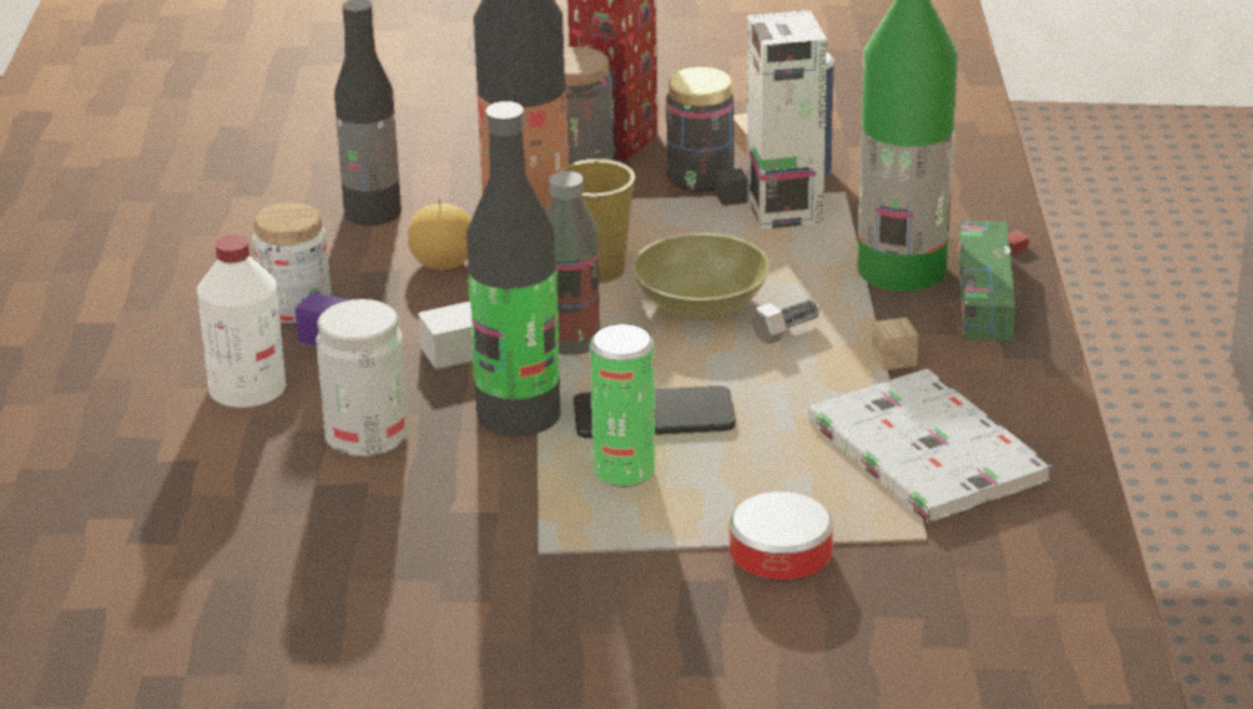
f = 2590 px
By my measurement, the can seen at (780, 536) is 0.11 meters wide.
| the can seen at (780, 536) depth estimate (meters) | 2.75 |
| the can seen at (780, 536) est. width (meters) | 0.11 |
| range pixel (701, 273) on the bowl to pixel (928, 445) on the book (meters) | 0.49 |
